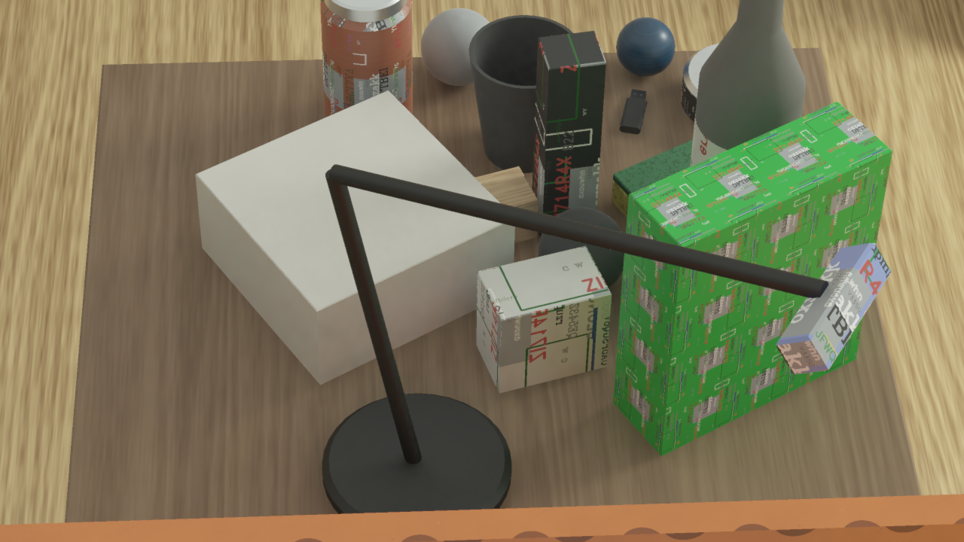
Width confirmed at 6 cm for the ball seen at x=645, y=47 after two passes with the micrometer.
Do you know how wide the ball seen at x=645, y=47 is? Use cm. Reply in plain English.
From what you told me, 6 cm.
